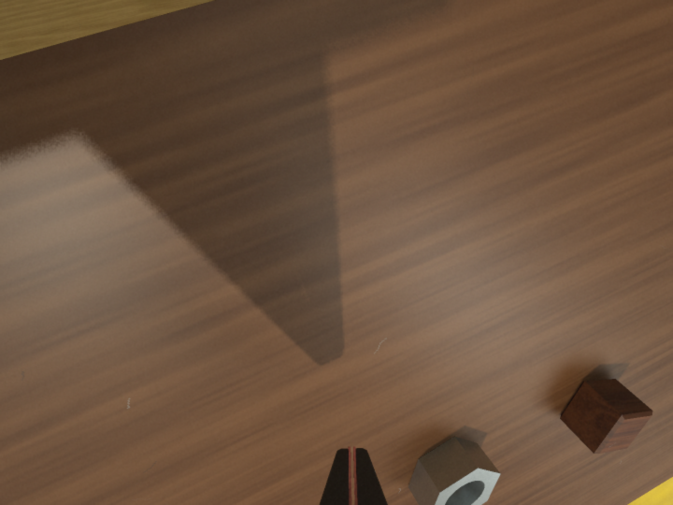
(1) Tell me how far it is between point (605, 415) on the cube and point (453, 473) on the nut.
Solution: 7.8 cm
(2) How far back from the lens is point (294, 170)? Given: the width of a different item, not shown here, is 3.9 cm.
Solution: 12.8 cm
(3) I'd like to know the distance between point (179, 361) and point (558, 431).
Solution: 20.7 cm
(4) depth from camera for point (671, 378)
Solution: 28.8 cm
